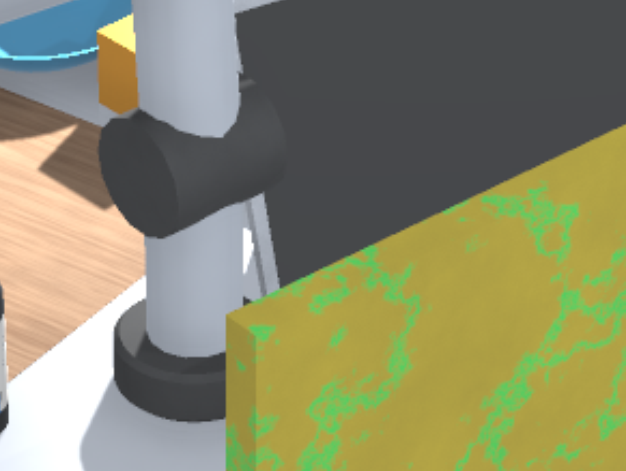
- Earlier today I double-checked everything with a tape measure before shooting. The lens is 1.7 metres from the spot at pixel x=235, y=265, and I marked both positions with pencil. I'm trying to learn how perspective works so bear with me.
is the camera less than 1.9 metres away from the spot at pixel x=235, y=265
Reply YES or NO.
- YES.
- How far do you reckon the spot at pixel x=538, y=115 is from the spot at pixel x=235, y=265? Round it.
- Straight line: 0.2 metres.
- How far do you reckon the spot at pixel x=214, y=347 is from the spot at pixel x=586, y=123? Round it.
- Straight line: 0.2 metres.
